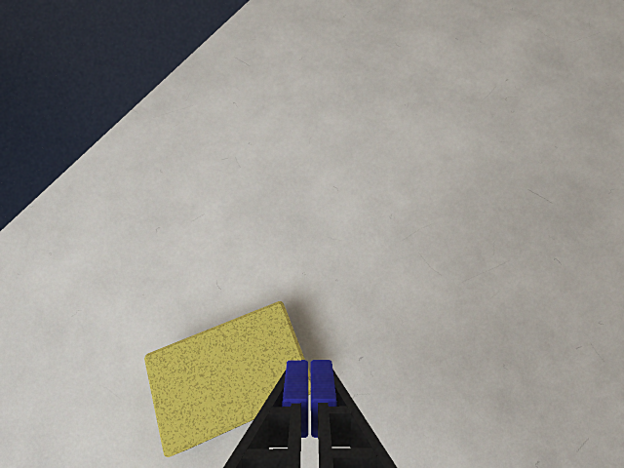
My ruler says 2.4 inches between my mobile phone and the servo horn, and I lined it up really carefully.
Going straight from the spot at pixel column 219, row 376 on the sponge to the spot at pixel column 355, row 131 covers 9 inches.
